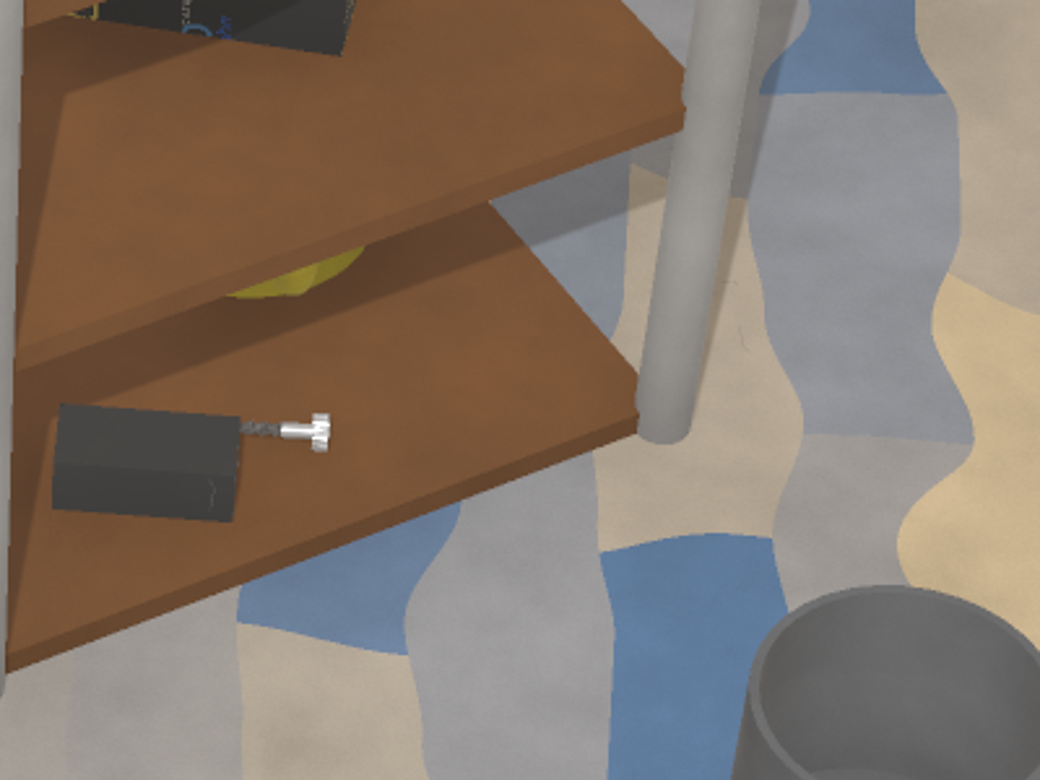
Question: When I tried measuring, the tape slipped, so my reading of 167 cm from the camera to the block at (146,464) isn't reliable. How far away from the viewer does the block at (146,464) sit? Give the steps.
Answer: True size ≈ 5.6 cm
Endpoints: (56, 456), (235, 469)
Apparent size = √((235 - 56)² + (469 - 456)²) = 179 px
Focal length ≈ 5210 px
Distance from the camera = focal length · true size / apparent size = 5210 · 5.6 / 179 = 163.0 cm
